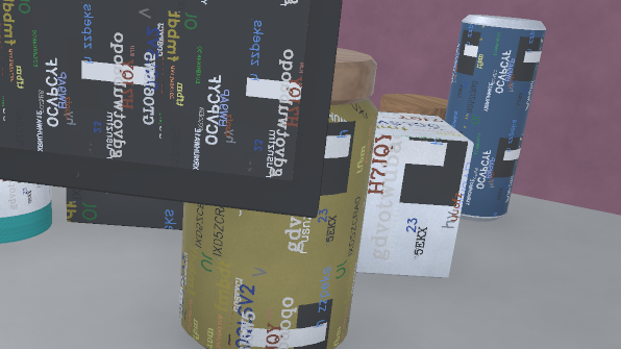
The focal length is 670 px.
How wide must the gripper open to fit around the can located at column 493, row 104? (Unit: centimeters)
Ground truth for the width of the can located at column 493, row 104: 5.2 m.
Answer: It looks closer to 5.2 cm, so I'd double-check that 5.2 m.
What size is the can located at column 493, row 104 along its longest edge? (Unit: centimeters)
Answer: About 13.3 cm.
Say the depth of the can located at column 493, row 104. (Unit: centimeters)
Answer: About 43.2 cm.
